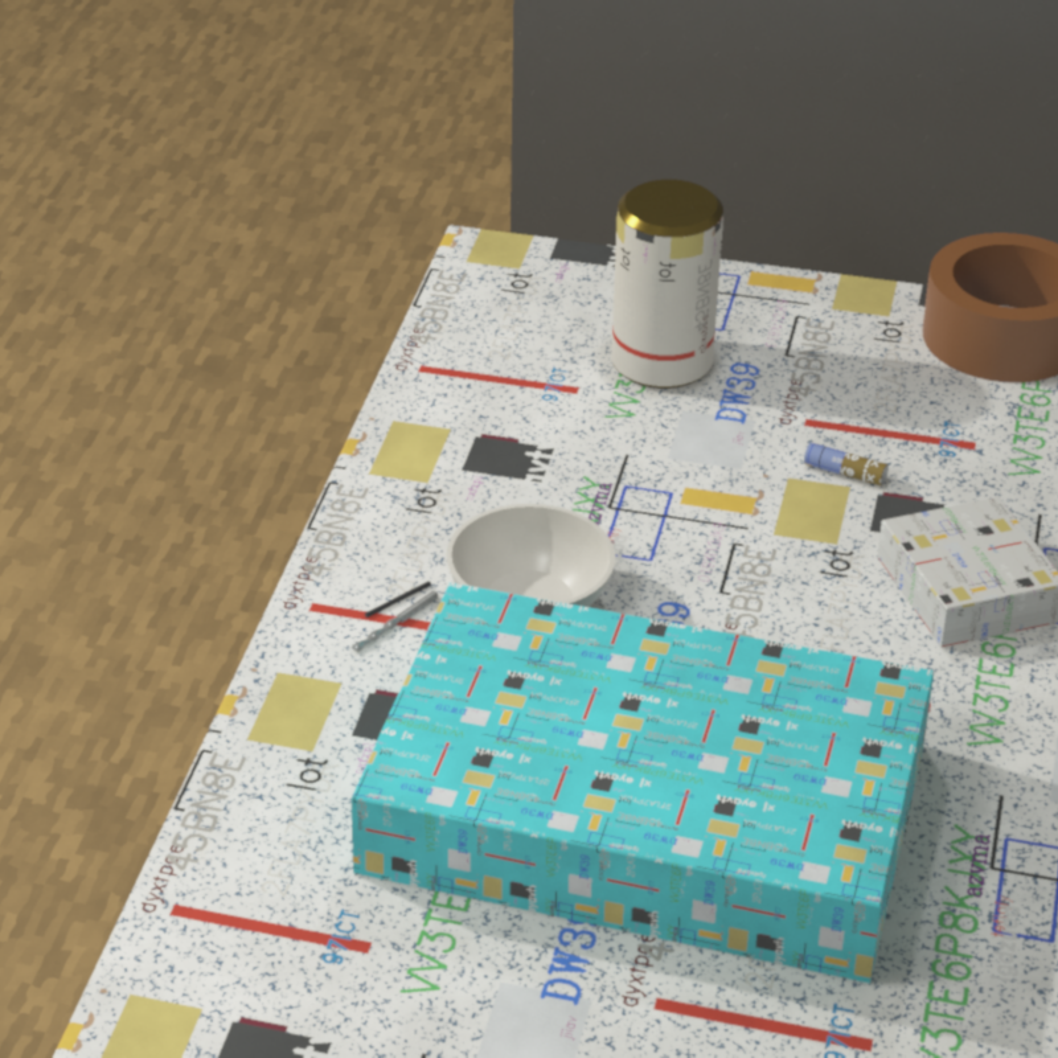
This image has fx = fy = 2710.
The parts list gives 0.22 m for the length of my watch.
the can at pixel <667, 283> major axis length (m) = 0.13
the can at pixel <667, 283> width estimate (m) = 0.06
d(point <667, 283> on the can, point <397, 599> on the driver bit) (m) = 0.28
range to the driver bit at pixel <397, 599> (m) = 1.59
